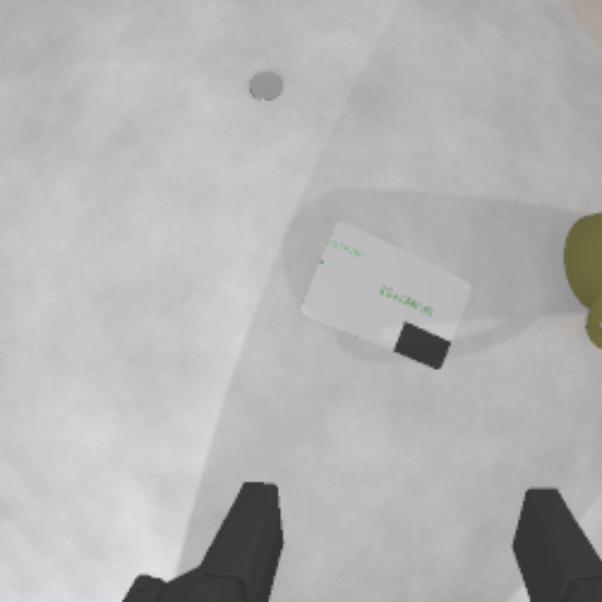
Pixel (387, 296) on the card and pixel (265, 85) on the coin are 13.9 centimeters apart.
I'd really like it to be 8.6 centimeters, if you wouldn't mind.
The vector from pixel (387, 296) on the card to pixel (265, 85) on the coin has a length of 13.9 centimeters.
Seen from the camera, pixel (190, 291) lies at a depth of 22.5 centimeters.
